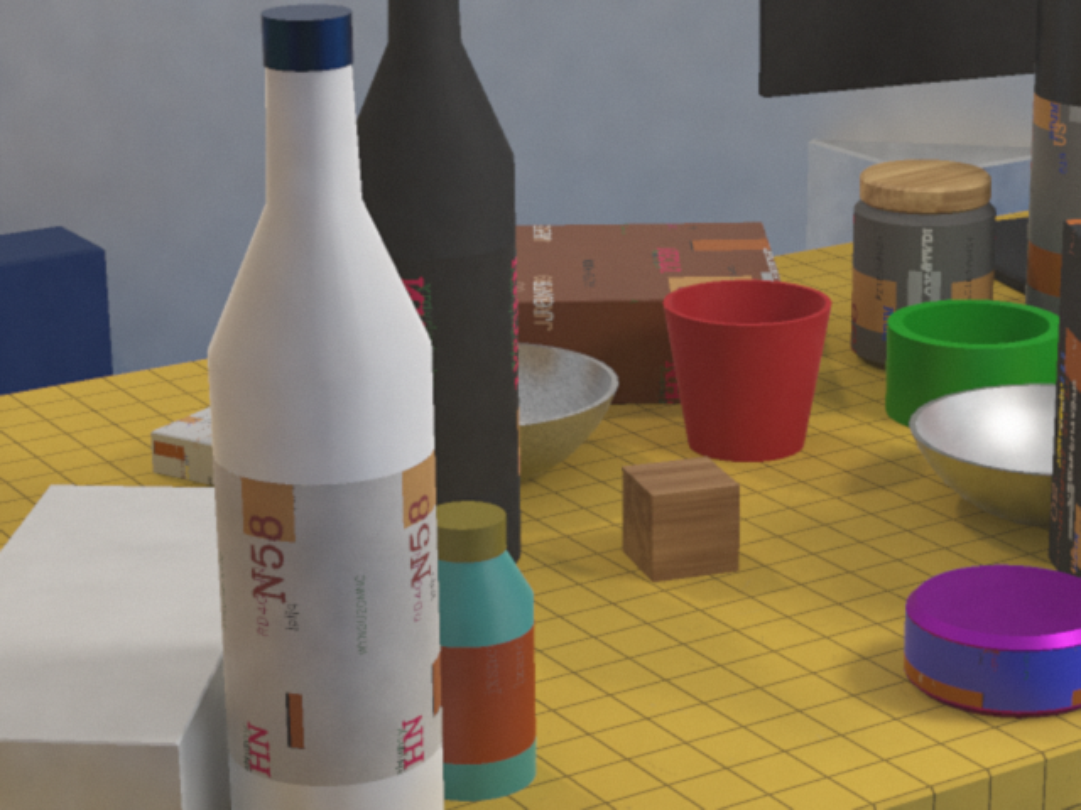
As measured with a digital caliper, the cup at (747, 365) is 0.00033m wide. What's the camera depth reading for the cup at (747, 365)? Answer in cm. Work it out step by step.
0.00033m can't be right, so I'll go by the picture.
True size ≈ 7.0 cm
Endpoints: (676, 371), (818, 371)
Size in the image = 818 − 676 = 142 px
Focal length ≈ 2810 px
Distance = focal length × true size / size in the image = 2810 × 7.0 / 142 = 138.5 cm
